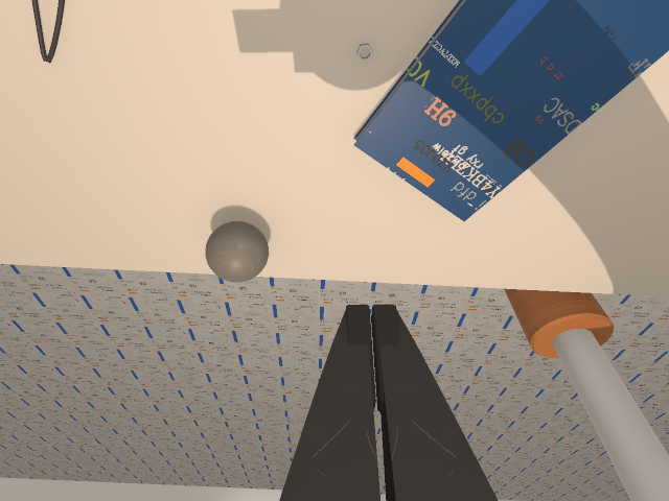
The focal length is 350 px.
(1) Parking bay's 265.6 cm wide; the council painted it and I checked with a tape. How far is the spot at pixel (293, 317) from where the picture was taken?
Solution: Approximately 180.4 cm.
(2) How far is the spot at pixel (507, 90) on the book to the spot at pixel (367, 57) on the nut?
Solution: Approximately 9.8 cm.
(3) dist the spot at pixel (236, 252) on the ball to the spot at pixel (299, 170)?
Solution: Approximately 8.8 cm.
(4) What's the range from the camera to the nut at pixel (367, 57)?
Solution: Approximately 23.4 cm.
